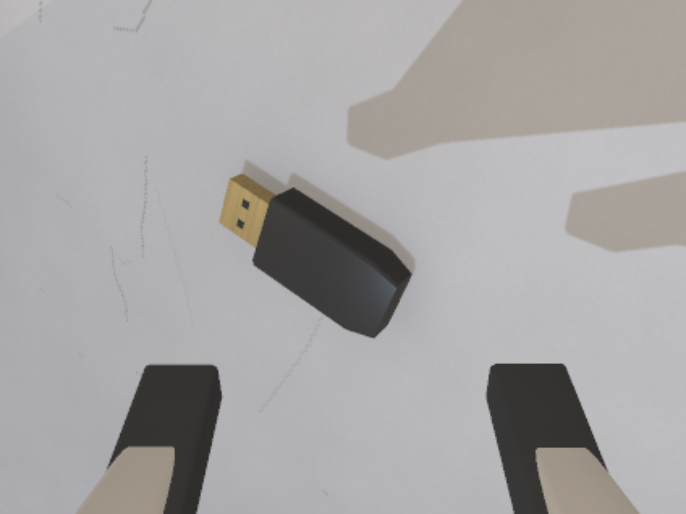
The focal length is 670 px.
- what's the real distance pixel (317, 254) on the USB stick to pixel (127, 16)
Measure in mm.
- 70 mm.
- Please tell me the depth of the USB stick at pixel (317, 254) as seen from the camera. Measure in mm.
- 135 mm.
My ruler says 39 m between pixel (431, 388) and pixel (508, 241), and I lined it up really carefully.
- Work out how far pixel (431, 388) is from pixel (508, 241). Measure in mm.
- 39 m can't be right. It looks like about 39 mm.
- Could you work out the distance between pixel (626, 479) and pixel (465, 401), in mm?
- 33 mm.
